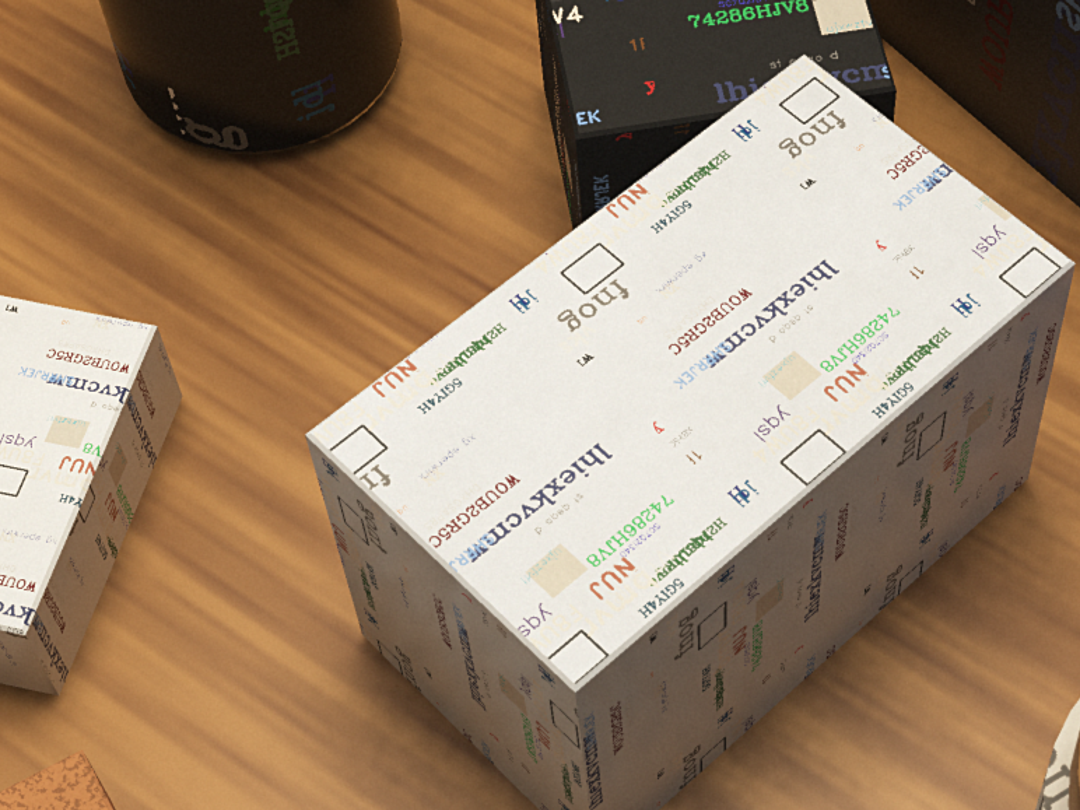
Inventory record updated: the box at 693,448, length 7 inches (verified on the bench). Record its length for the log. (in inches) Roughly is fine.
7 inches
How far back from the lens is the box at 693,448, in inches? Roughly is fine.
20 inches
